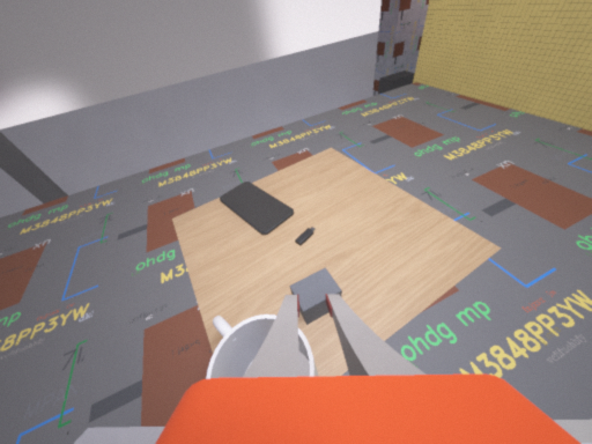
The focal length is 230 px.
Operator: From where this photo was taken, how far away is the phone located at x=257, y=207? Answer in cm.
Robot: 40.1 cm
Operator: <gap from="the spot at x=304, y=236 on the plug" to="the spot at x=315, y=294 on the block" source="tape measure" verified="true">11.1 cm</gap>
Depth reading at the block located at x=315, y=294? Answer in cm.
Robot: 24.7 cm
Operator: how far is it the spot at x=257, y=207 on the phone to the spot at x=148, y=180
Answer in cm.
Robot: 30.6 cm
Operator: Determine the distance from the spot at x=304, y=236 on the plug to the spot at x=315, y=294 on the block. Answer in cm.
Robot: 11.1 cm
